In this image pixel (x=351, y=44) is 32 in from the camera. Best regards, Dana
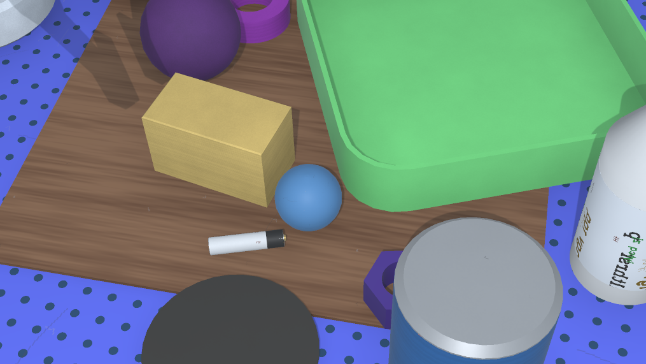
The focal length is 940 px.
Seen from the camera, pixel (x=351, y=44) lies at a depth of 32 in.
